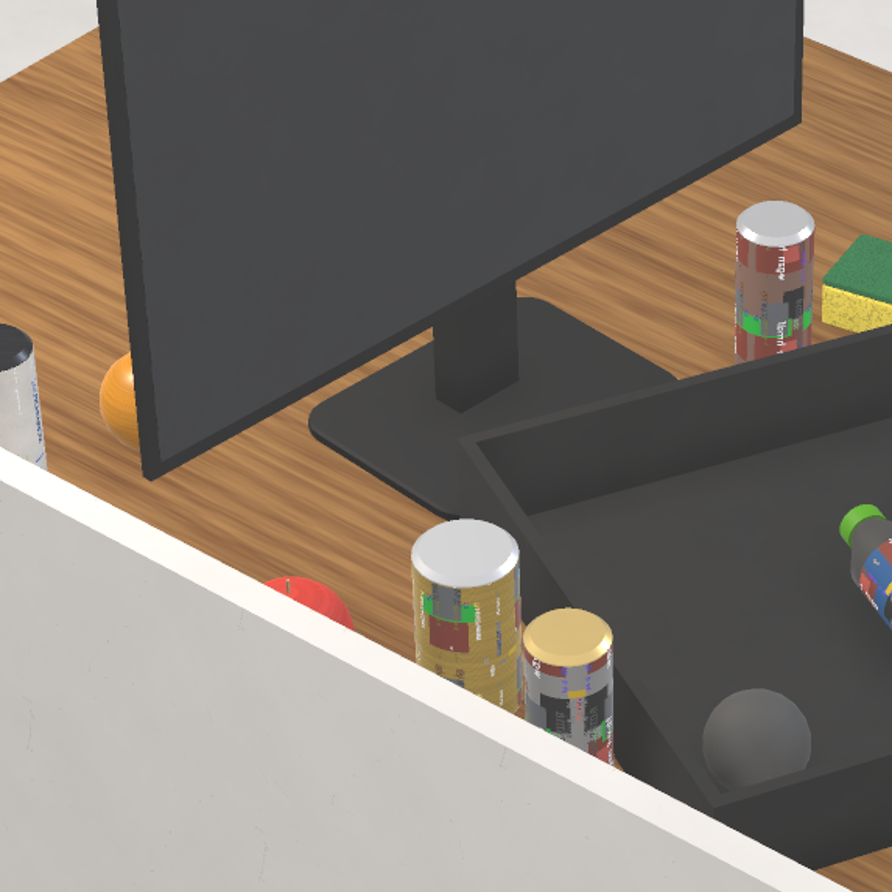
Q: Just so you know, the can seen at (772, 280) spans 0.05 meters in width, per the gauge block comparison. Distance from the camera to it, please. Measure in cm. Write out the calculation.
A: Physical span = 5.0 cm, as given
Edge pixels: (737, 282), (811, 282)
Apparent span = 811 − 737 = 74 px
Focal length ≈ 4190 px
Distance from the camera = focal length × physical span ÷ apparent span = 4190 × 5.0 ÷ 74 = 283.1 cm
